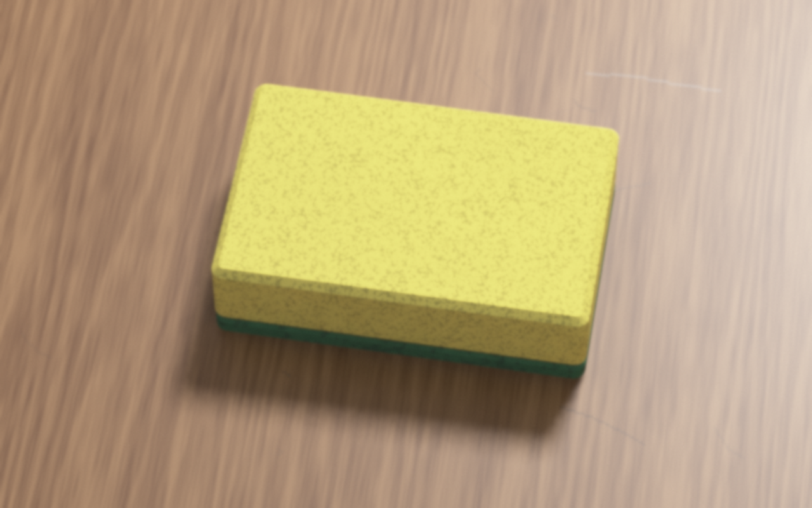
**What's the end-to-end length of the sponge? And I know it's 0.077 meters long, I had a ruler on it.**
0.077 meters.

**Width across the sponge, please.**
Roughly 0.053 meters.

